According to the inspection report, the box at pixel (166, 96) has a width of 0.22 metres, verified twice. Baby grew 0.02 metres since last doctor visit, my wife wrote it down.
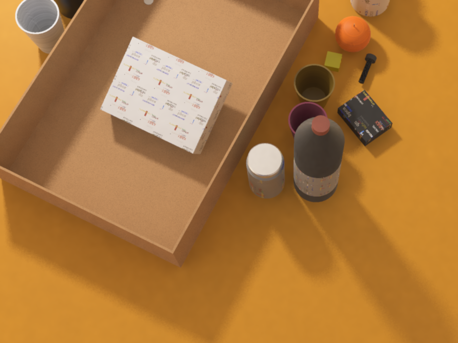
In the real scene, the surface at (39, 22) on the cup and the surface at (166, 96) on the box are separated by 0.34 metres, point to point.
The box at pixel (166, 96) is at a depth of 1.75 metres.
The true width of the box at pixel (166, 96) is 0.22 metres.
